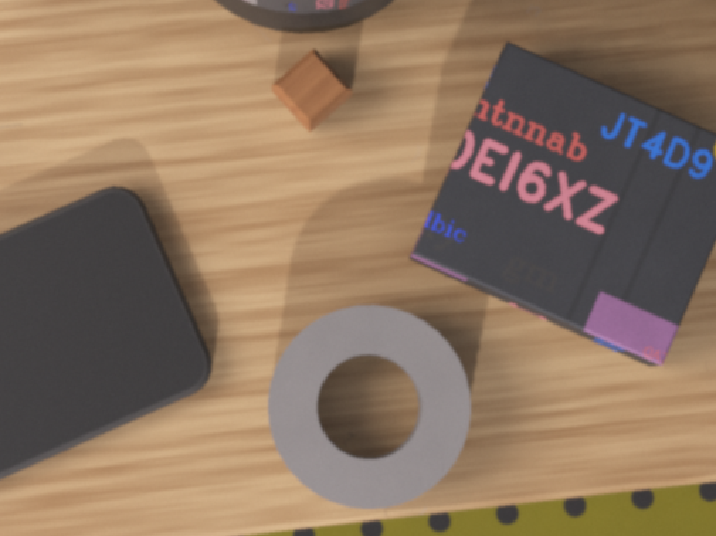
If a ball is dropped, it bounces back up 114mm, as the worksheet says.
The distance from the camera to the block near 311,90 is 702mm.
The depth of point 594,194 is 691mm.
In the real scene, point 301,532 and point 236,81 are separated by 867mm, point to point.
